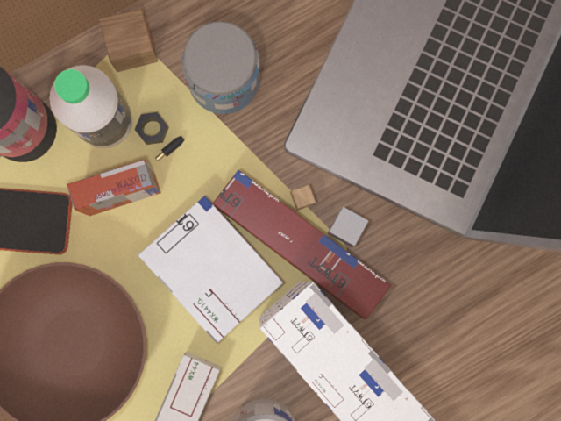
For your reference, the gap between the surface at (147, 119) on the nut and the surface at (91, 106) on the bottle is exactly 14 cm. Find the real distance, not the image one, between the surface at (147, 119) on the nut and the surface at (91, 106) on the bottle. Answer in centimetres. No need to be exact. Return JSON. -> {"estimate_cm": 14}
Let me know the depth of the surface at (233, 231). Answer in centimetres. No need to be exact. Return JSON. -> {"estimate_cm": 95}
